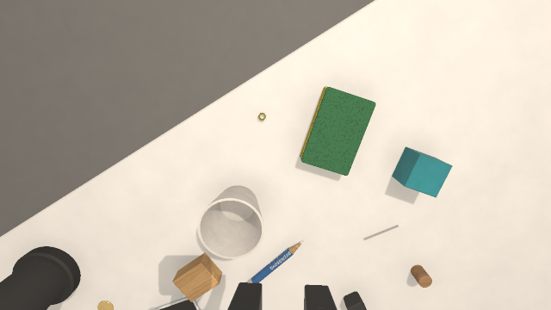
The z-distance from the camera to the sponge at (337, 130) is 15.6 inches.
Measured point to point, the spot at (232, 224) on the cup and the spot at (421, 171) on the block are 10.5 inches apart.
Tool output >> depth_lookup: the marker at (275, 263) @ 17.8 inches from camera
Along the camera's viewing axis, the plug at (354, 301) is 18.1 inches out.
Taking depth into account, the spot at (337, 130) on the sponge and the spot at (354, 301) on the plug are 10.4 inches apart.
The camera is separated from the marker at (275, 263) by 17.8 inches.
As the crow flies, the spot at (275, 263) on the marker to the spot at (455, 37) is 15.4 inches.
